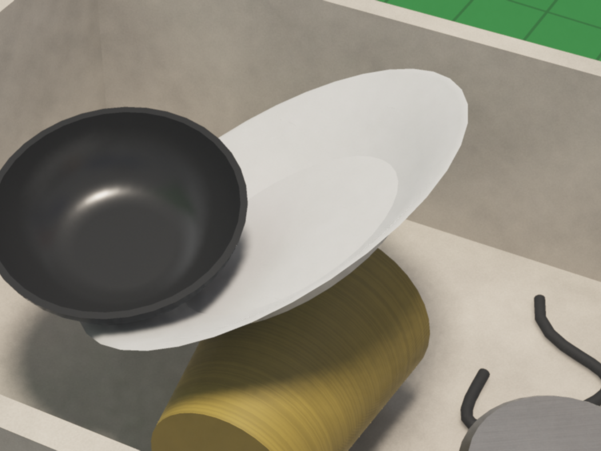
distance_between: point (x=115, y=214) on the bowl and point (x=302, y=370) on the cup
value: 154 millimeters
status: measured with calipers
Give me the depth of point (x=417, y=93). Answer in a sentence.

Point (x=417, y=93) sits 752 millimeters from the camera.

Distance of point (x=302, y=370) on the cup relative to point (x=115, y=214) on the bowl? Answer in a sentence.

Taking depth into account, point (x=115, y=214) on the bowl and point (x=302, y=370) on the cup are 154 millimeters apart.

